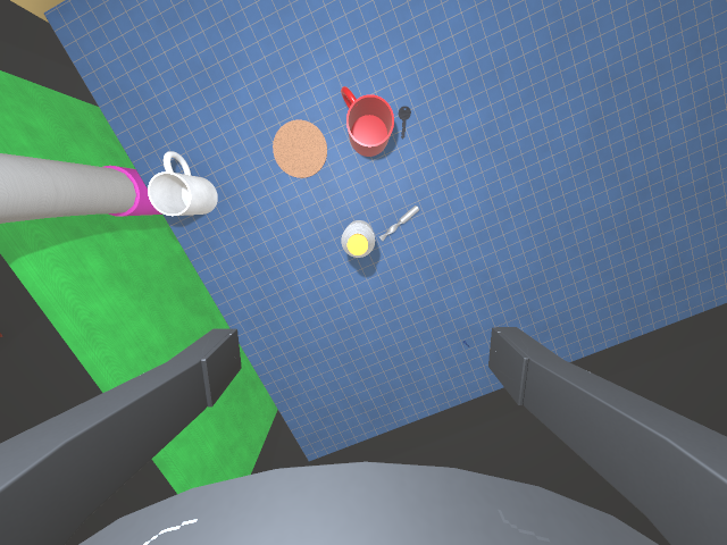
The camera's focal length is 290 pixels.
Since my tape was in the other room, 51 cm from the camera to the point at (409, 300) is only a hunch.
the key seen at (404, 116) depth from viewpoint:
52 cm
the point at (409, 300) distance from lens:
60 cm
